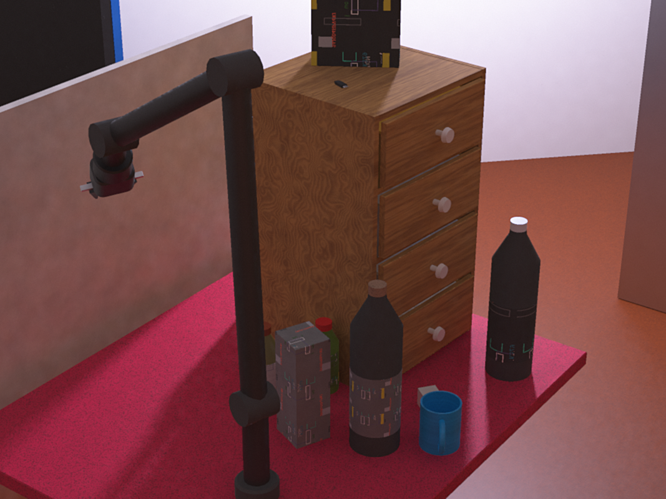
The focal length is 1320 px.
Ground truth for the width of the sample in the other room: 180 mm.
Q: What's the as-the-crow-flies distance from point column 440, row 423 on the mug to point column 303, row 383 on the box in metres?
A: ~0.24 m
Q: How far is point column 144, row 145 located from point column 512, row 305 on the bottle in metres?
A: ~0.78 m
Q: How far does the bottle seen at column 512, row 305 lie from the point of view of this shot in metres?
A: ~2.39 m
